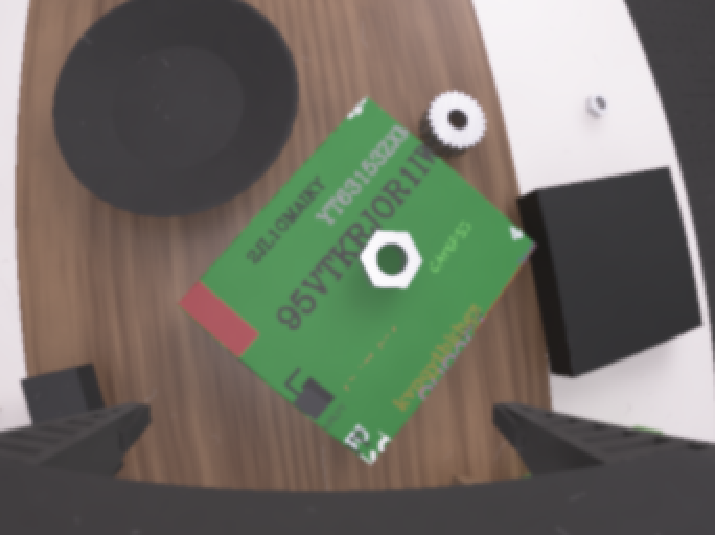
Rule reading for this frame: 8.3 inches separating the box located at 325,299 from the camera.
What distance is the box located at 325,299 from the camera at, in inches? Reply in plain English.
8.3 inches.

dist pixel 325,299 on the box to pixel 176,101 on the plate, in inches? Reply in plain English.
I get 4.7 inches.

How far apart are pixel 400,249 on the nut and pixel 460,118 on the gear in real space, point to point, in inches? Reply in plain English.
I get 3.3 inches.

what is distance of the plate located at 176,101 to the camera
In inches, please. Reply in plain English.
9.1 inches.

